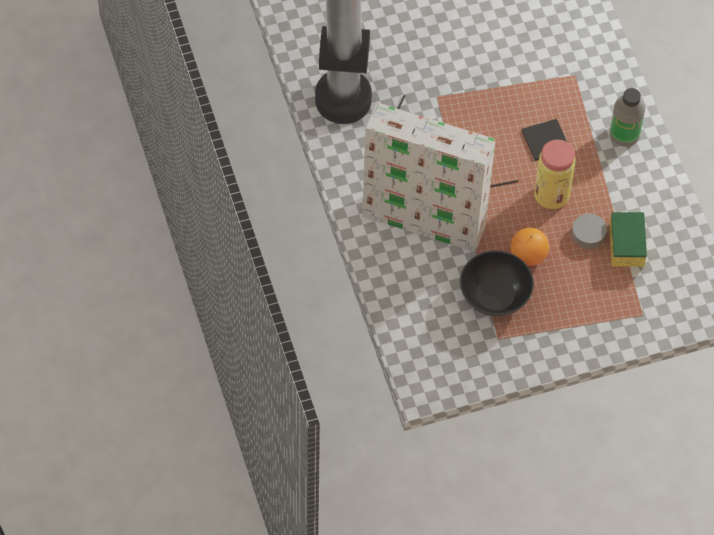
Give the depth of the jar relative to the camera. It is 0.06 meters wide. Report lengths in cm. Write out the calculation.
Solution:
True span = 6.0 cm (from the question)
Endpoints: (537, 171), (572, 176)
Apparent span = √((572 − 537)² + (176 − 171)²) = 35 px
Focal length ≈ 2760 px
Distance from the camera = focal length × true span / apparent span = 2760 × 6.0 / 35 = 473.1 cm
